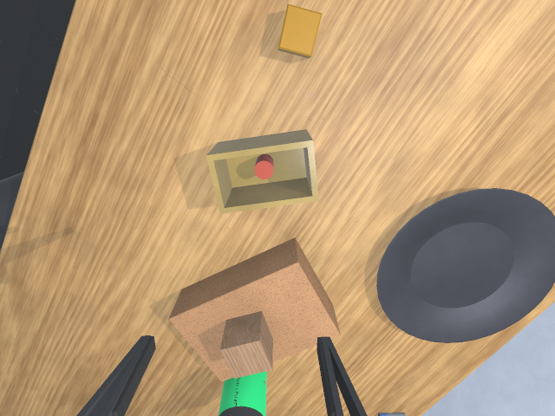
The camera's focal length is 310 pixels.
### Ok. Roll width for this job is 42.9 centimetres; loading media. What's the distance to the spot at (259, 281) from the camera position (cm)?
35.6 centimetres from the camera.

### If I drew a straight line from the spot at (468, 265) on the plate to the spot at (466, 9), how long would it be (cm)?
About 30.1 centimetres, straight-line.

